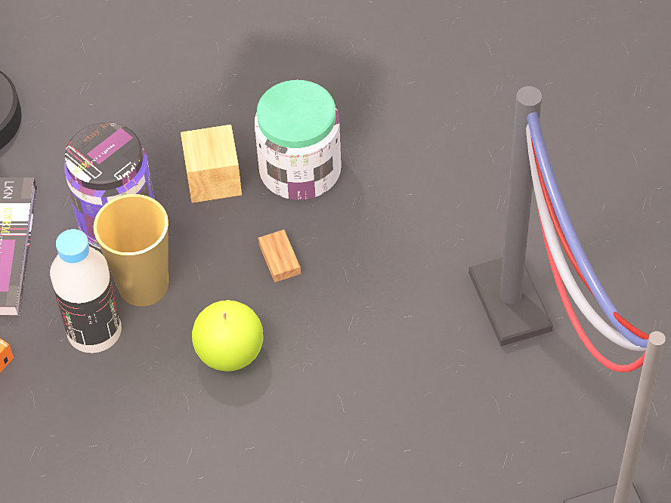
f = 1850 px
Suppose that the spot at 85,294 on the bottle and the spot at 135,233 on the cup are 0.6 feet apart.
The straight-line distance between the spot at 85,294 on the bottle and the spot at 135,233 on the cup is 0.6 feet.
